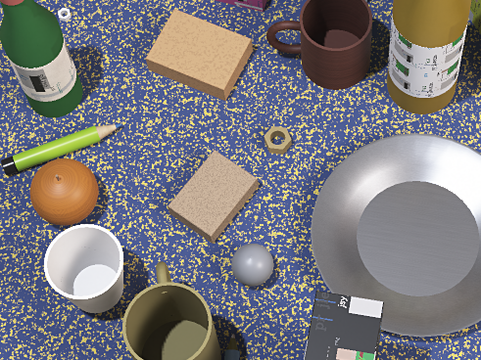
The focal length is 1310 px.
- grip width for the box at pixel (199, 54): 0.1 m.
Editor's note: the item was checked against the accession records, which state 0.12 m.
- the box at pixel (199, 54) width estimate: 0.12 m.
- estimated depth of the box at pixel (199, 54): 1.74 m.
